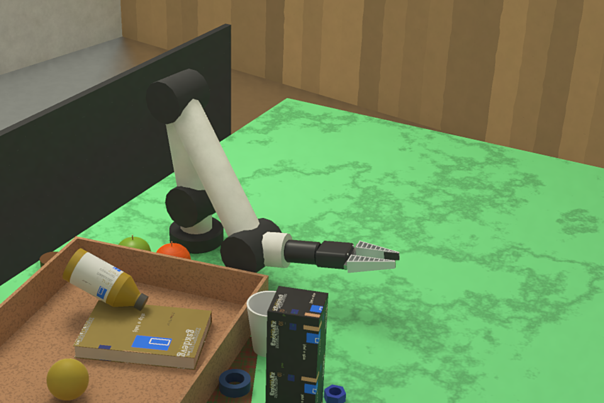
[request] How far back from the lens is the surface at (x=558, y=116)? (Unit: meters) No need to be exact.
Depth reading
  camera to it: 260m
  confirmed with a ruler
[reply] 260m can't be right. It looks like about 4.5m.
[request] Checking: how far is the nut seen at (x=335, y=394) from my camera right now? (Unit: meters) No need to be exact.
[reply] 1.6m
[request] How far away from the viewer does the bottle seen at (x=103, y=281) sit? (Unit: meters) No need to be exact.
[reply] 1.7m
